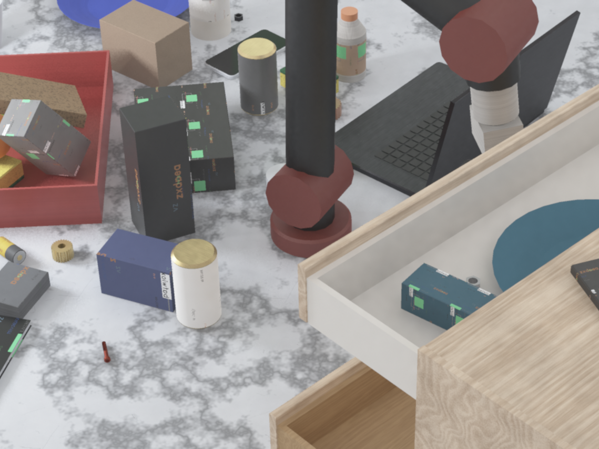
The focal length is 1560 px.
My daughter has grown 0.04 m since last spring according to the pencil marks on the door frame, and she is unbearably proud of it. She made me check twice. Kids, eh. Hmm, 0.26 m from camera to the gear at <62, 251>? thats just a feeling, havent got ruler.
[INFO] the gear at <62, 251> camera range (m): 2.39
